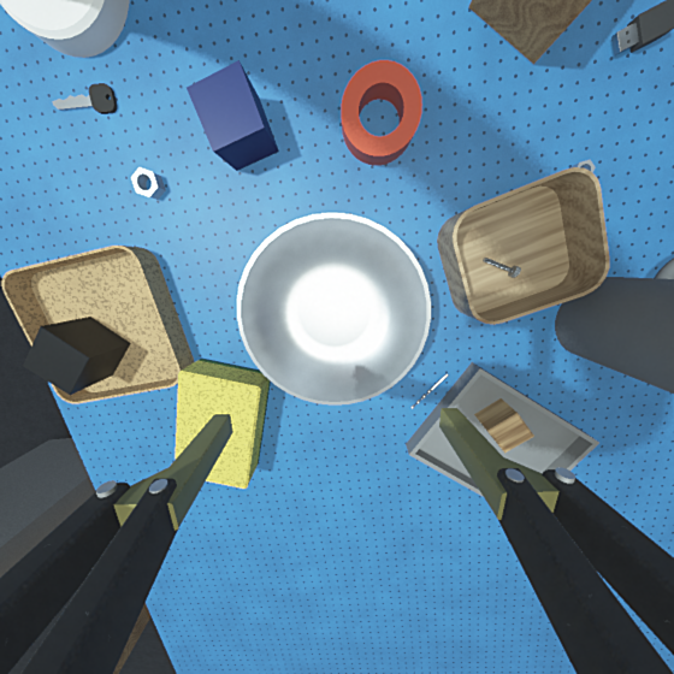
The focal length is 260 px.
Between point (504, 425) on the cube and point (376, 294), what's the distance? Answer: 161 mm.
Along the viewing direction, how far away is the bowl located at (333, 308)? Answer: 240 mm.
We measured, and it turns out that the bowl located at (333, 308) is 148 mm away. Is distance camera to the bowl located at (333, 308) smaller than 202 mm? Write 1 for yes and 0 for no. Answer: 1
